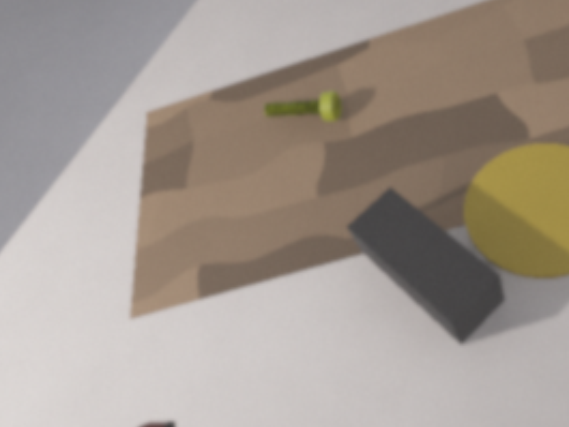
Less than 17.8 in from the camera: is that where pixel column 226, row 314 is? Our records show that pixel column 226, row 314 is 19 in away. No.
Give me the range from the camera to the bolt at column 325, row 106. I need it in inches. 20.7
